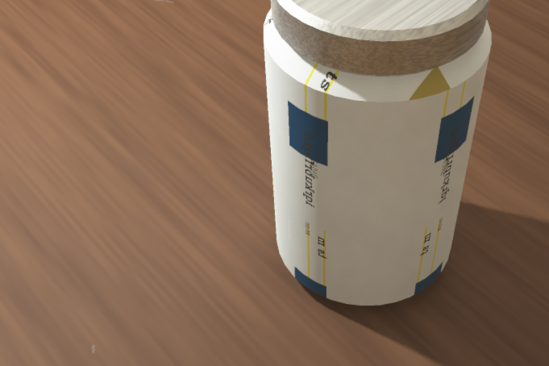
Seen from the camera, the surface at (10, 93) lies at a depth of 37.4 cm.
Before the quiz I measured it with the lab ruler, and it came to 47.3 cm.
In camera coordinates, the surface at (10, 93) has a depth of 47.3 cm.
